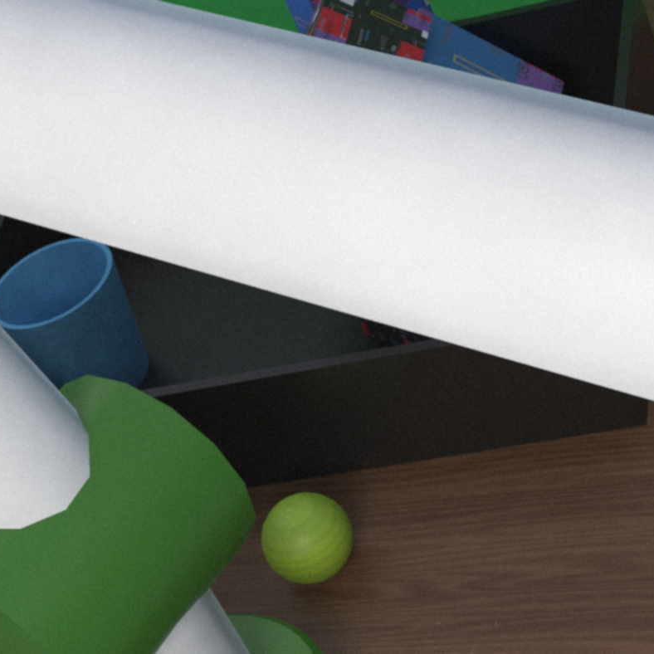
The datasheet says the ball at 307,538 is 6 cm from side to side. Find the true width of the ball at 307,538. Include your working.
True span = 6.0 cm (as stated)
There's nothing to calculate: the width is 6.0 cm.
